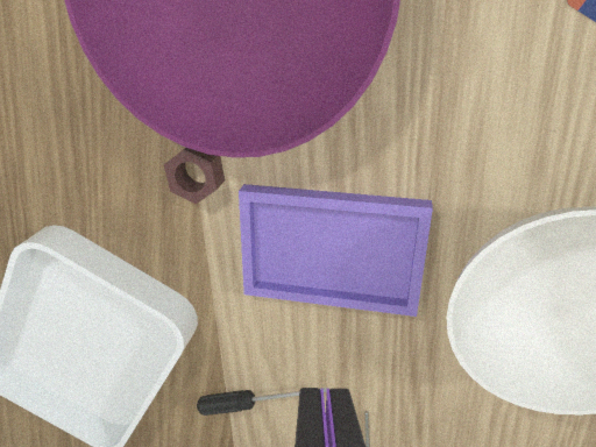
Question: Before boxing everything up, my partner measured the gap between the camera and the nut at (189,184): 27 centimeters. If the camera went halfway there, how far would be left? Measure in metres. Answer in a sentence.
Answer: Going by the figure you gave, it's 0.135 metres.

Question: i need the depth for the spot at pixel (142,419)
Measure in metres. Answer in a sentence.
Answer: The depth is 0.382 metres.

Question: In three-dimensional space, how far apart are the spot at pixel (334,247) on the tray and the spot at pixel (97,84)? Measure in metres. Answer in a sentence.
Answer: It comes to 0.157 metres.

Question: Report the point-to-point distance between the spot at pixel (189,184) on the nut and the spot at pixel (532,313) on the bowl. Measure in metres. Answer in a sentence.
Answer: It comes to 0.203 metres.

